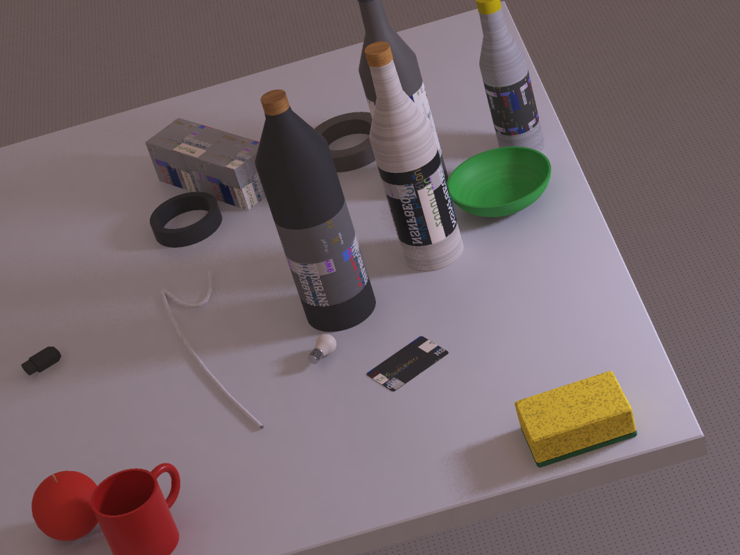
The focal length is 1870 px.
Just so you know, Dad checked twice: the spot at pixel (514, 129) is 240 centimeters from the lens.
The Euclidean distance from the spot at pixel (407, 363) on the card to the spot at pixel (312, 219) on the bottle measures 20 centimeters.
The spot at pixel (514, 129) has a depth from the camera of 240 centimeters.
